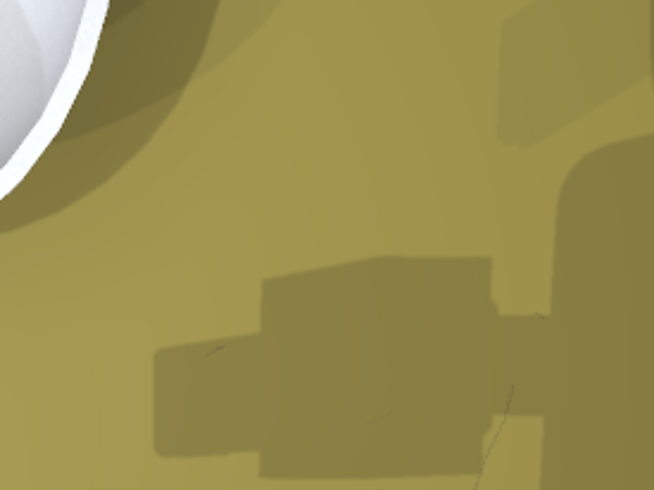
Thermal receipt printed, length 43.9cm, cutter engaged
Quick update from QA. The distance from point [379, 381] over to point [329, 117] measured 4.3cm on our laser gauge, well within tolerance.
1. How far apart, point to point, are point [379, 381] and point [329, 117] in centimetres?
4.3cm
